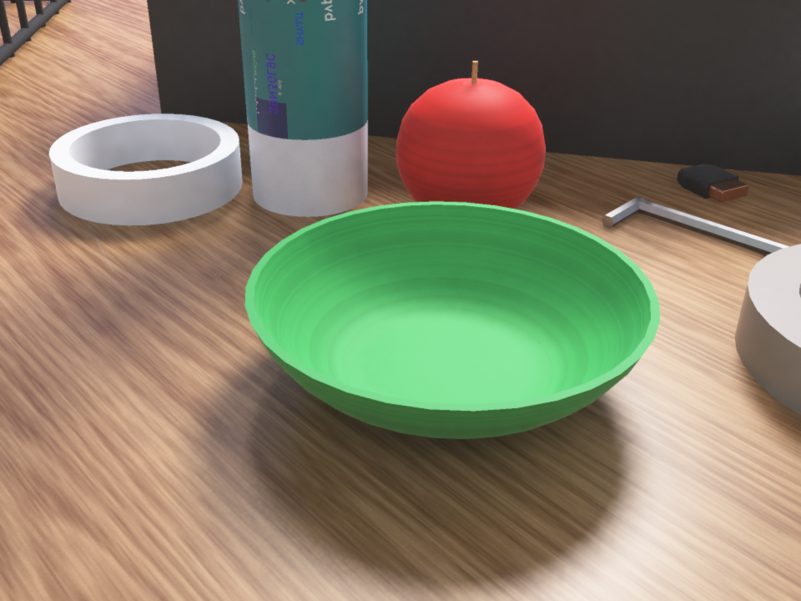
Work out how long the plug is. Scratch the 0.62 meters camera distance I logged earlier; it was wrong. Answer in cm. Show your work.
Depth ≈ 46.7 cm
Endpoints: (681, 169), (743, 196)
Size in pixels = √((743 − 681)² + (196 − 169)²) = 68 px
Focal length ≈ 880 px
True size = depth × size in pixels / focal length = 46.7 × 68 / 880 = 3.6 cm
